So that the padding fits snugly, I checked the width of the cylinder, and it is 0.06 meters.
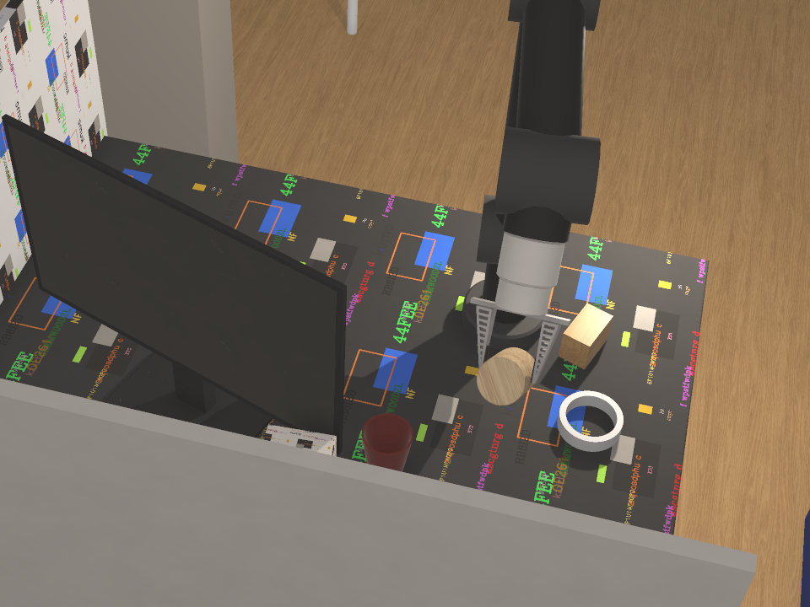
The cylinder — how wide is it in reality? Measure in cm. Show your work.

Real span ≈ 6.0 cm (as stated)
So the width is 6.0 cm.
